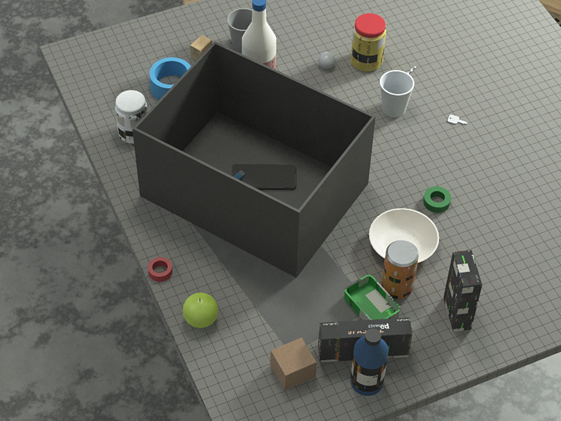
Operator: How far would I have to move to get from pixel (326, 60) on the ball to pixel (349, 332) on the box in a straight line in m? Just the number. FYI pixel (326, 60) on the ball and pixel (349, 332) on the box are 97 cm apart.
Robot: 0.97
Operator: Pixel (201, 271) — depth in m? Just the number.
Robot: 3.28
